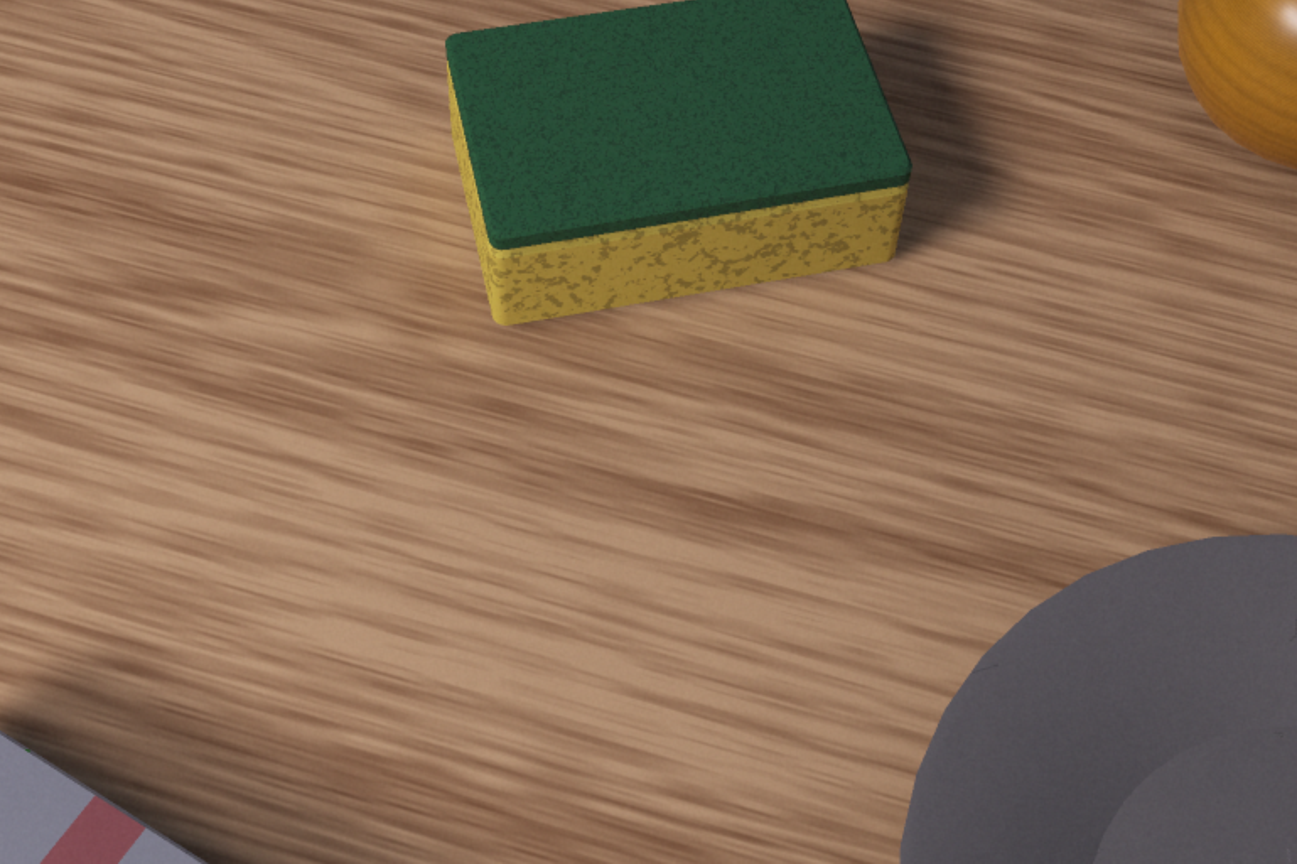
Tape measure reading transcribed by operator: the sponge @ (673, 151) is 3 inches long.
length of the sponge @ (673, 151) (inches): 3
